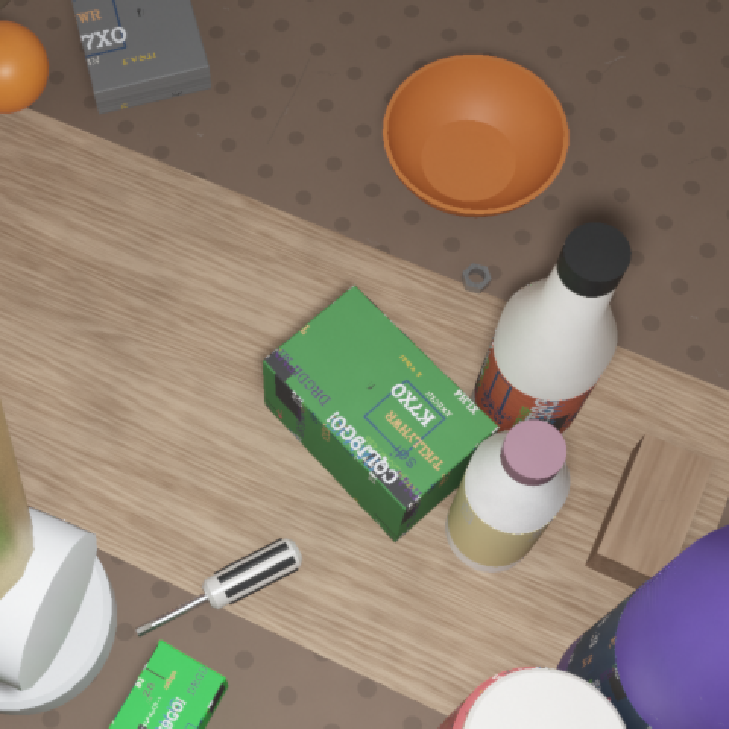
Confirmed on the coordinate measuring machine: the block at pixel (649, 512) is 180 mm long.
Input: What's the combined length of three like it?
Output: 540 mm
